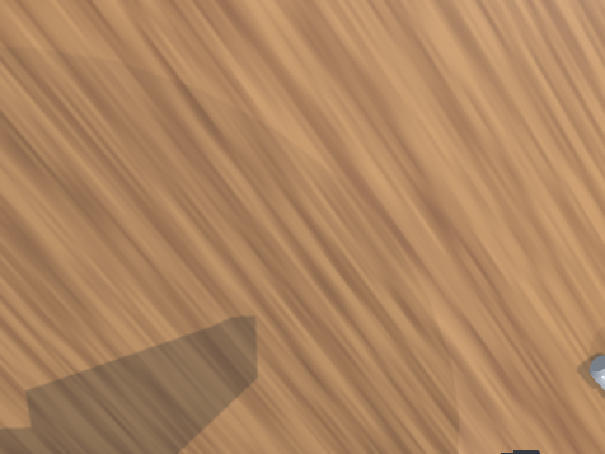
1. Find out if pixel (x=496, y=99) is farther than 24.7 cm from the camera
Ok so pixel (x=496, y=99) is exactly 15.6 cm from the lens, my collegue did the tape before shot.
no
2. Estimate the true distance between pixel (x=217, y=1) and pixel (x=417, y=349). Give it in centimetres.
8.4 cm
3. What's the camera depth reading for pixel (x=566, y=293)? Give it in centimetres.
17.3 cm
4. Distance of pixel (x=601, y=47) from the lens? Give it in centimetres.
15.3 cm
